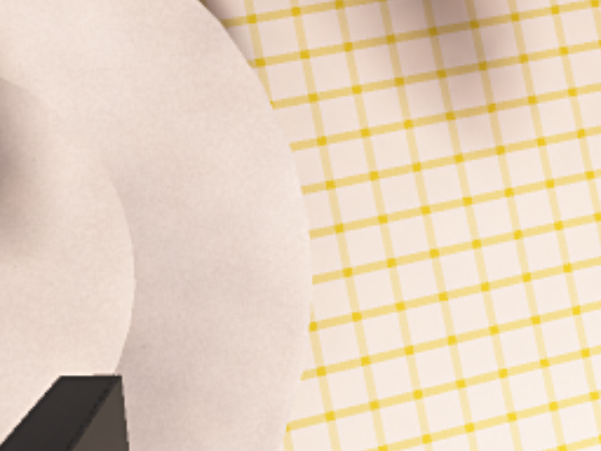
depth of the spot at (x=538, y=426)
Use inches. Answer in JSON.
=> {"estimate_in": 9.3}
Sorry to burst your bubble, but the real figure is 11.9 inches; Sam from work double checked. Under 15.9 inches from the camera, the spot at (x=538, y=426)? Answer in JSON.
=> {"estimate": true}
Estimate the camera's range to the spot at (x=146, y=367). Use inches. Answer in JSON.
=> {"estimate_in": 11.4}
